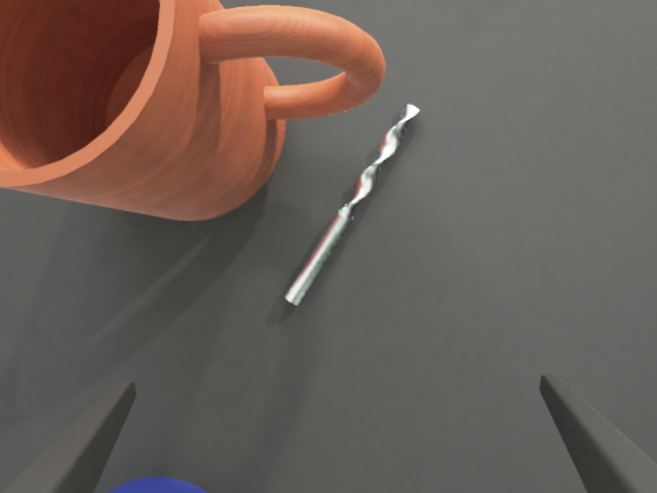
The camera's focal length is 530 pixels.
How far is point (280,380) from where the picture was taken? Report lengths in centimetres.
Close to 17.8 cm.
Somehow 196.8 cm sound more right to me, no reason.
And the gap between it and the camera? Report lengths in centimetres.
I'd say 17.8 cm.
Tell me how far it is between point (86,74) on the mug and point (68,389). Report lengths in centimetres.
It's about 10.9 cm.
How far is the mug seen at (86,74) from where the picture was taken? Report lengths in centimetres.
I'd estimate 17.3 cm.
